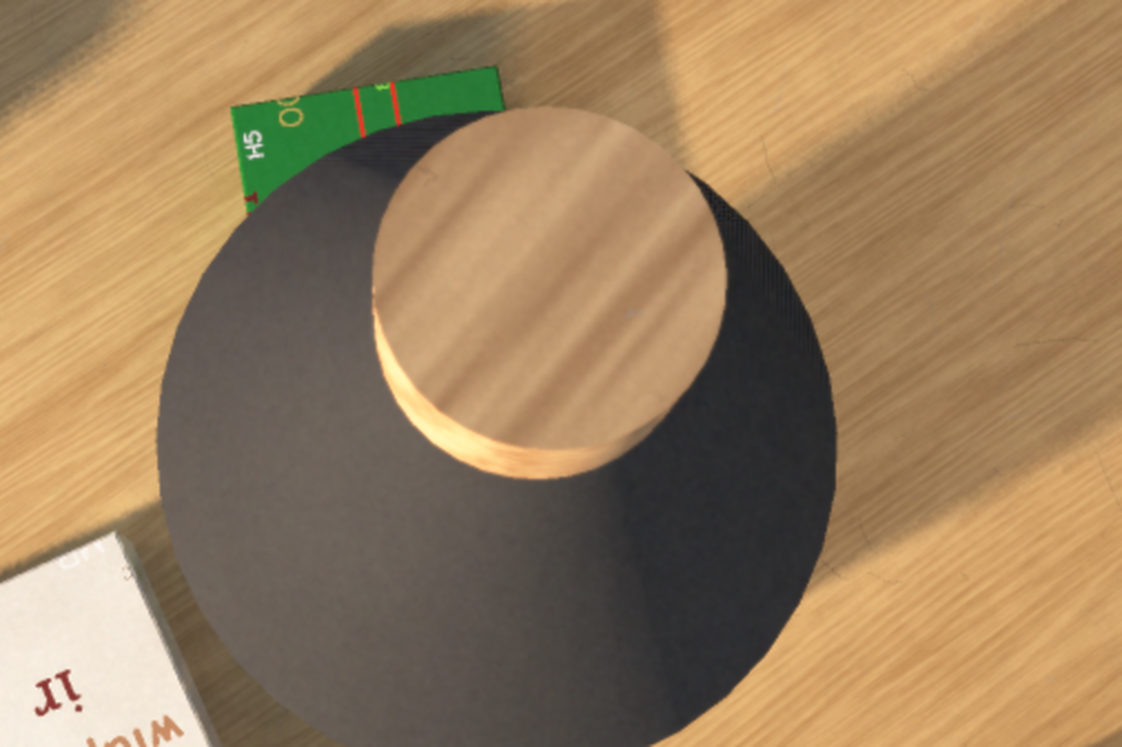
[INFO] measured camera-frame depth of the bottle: 147 mm
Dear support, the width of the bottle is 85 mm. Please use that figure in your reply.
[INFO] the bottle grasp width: 85 mm
